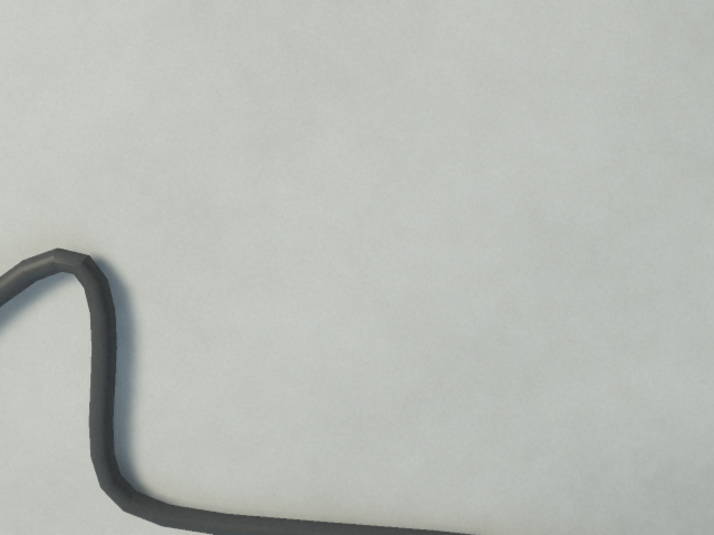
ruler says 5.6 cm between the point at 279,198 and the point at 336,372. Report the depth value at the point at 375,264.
Around 20.1 cm.
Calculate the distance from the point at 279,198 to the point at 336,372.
5.6 cm.
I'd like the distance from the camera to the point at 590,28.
Around 17.8 cm.
